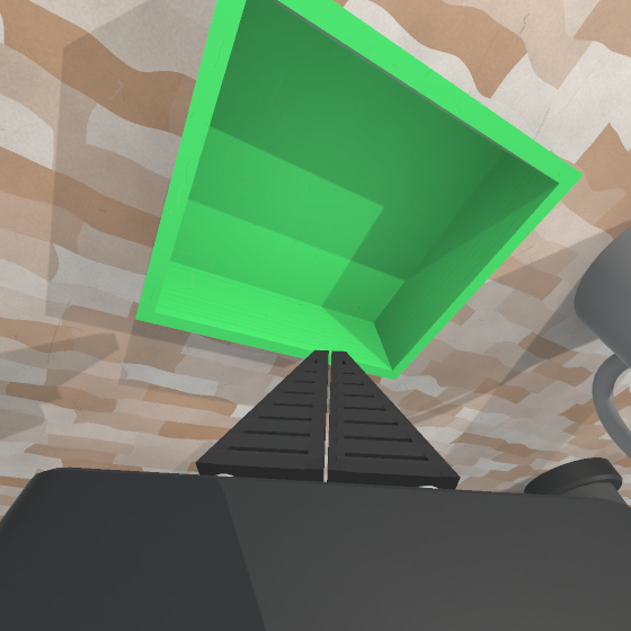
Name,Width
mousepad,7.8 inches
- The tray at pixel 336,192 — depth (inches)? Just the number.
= 5.5
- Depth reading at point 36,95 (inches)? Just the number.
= 4.3
